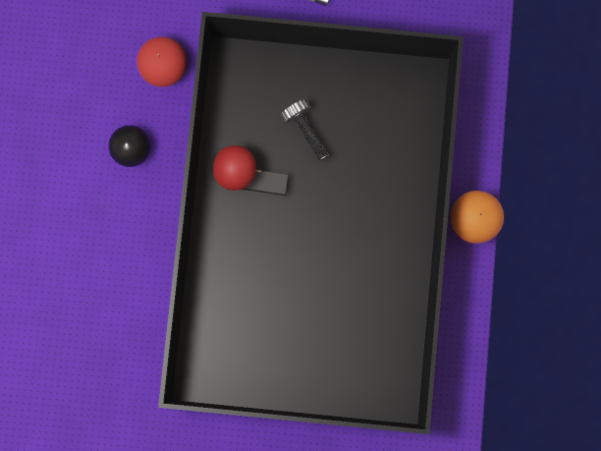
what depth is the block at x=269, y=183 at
It's about 1.83 m away.
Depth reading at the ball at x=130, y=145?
The depth is 1.8 m.
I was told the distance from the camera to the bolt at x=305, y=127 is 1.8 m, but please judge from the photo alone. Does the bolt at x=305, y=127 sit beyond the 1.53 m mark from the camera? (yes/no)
Yes
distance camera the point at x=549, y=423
The point at x=549, y=423 sits about 2.68 m away.
